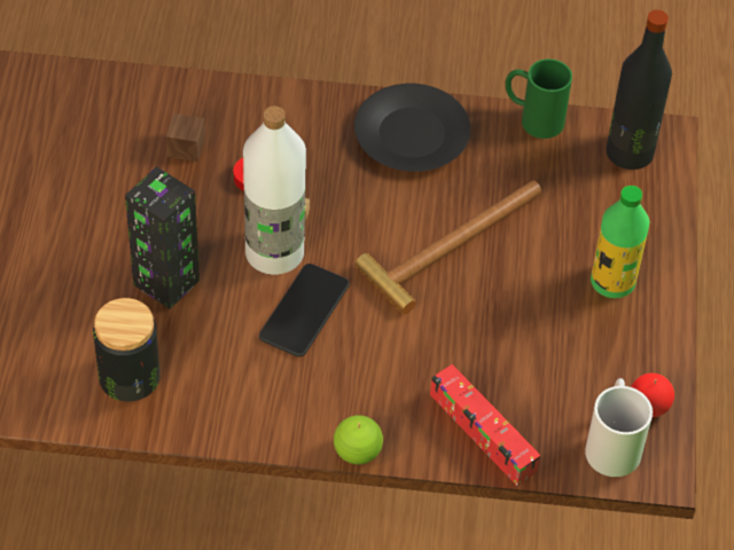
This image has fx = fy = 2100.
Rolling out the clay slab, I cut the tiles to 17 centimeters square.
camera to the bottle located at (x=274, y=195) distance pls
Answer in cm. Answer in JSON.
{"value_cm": 298}
